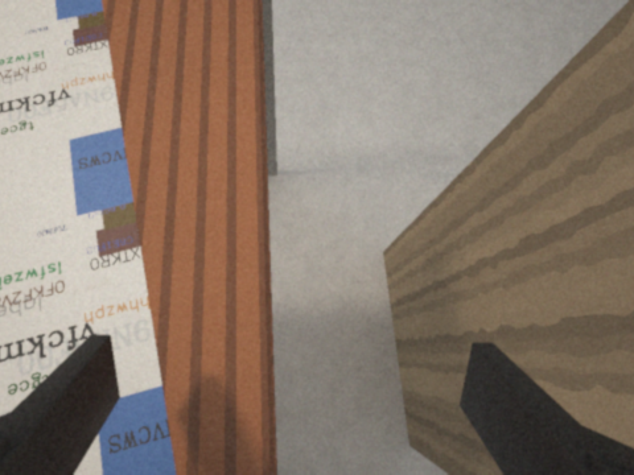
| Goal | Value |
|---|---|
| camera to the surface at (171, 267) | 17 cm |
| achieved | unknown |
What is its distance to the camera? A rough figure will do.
Somewhere near 15 cm.
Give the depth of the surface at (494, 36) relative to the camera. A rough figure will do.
149 cm from the camera.
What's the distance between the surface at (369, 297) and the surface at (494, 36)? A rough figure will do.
Estimated: 119 cm.
